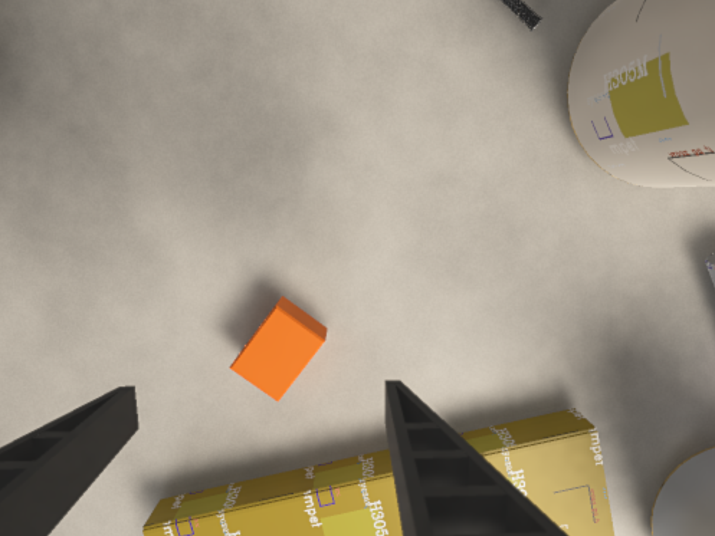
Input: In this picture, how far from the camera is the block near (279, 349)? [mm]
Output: ~174 mm
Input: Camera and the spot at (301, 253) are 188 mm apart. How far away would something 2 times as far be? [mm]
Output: 376 mm
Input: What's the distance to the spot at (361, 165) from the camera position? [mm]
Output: ~183 mm
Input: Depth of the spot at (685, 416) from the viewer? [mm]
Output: ~201 mm
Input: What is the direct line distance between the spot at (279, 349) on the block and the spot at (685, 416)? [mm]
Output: ~174 mm
